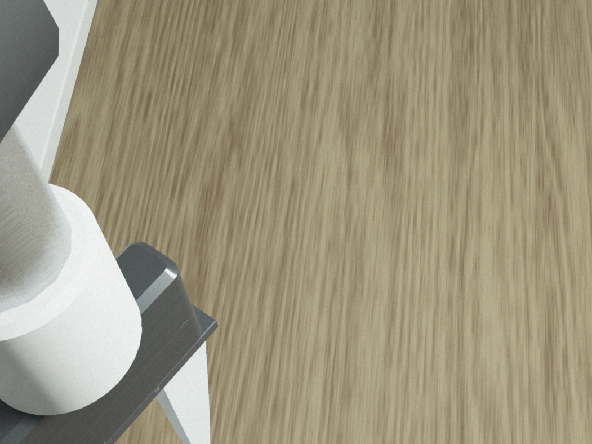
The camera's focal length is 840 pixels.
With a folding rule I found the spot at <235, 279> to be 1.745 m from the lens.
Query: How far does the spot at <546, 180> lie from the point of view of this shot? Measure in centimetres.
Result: 189.9
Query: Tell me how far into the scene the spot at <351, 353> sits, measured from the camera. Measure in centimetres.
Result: 169.5
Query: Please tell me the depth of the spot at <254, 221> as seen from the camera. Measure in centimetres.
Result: 180.5
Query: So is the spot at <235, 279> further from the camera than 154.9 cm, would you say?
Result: yes
